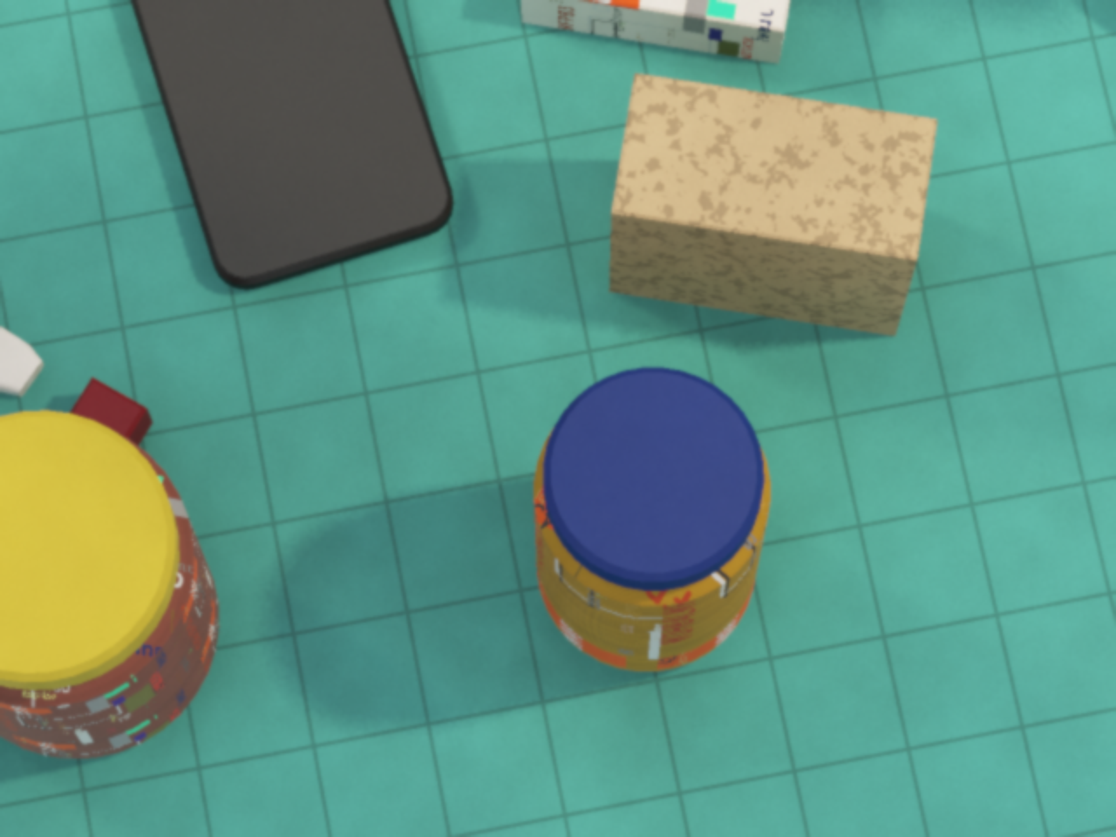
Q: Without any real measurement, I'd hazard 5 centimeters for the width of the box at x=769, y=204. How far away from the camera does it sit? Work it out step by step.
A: Physical size ≈ 8.4 cm
Edges: (618, 181), (921, 228)
Size in pixels = √((921 − 618)² + (228 − 181)²) = 307 px
Focal length ≈ 3970 px
Depth = focal length × physical size ÷ size in pixels = 3970 × 8.4 ÷ 307 = 108.6 cm
